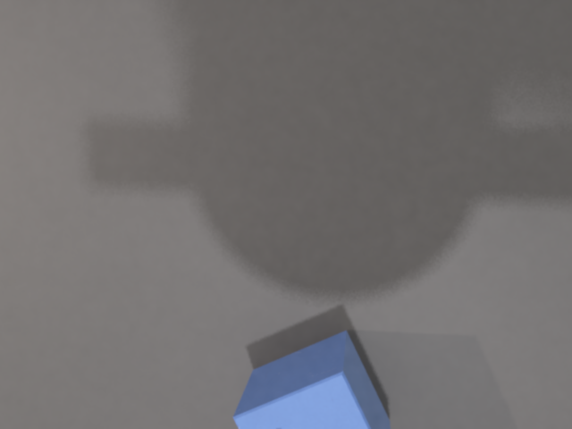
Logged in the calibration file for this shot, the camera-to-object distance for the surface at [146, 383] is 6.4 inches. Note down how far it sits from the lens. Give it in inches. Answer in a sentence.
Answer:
You said it's 6.4 inches.
